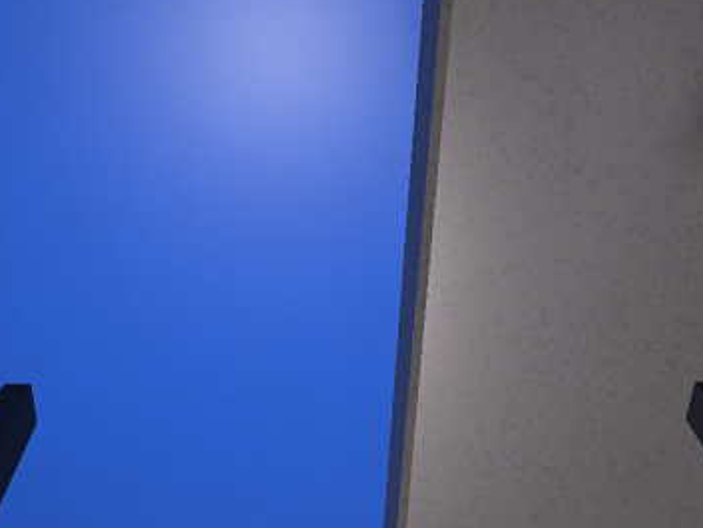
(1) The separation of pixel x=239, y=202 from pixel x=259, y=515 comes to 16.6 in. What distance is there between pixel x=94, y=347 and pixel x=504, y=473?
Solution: 30.2 in.
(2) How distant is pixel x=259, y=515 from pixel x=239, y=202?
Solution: 16.6 in.
